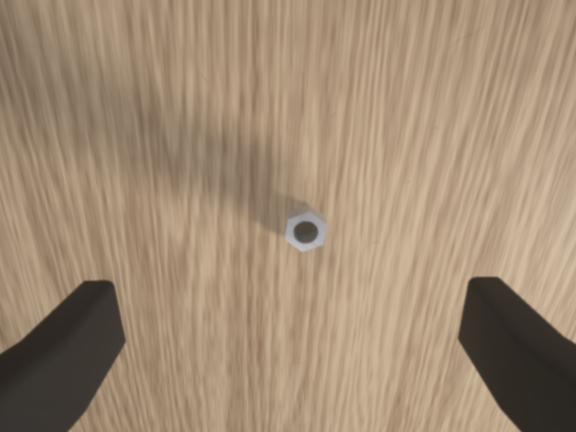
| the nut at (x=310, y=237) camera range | 131 mm |
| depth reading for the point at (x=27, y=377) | 72 mm |
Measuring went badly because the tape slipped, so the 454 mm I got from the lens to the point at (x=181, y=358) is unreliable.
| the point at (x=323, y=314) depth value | 149 mm |
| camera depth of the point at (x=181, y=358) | 159 mm |
